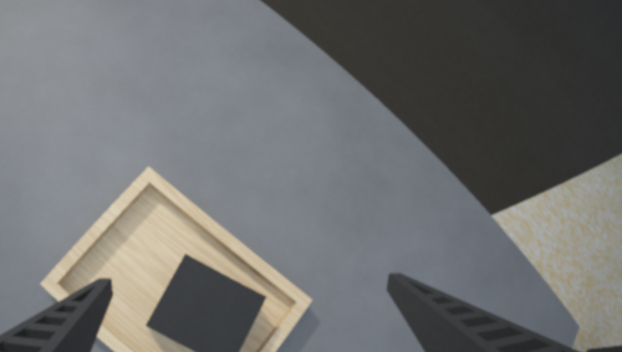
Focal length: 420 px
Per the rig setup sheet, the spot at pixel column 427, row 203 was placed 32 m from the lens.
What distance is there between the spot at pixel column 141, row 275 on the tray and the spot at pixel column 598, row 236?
230.4cm
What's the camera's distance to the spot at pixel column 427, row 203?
About 32.1cm, going by the photo. Is 32 m a typo?
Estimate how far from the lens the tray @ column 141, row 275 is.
22.4cm
